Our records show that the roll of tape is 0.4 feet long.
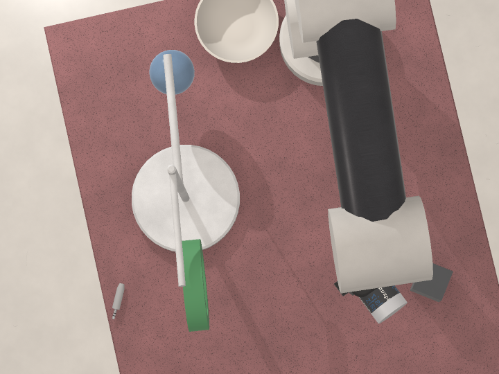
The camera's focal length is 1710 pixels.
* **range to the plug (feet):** 8.5
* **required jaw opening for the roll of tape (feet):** 0.1
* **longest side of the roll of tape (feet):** 0.4
